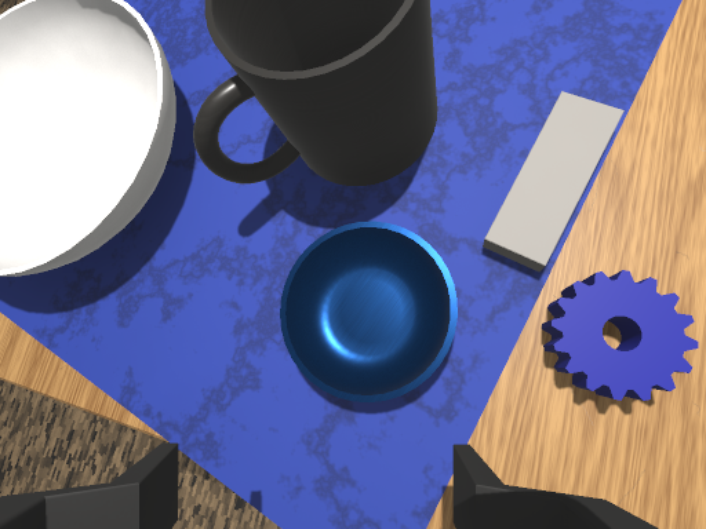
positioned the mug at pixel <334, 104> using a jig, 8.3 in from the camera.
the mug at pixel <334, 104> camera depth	8.3 in.
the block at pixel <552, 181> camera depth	10.2 in.
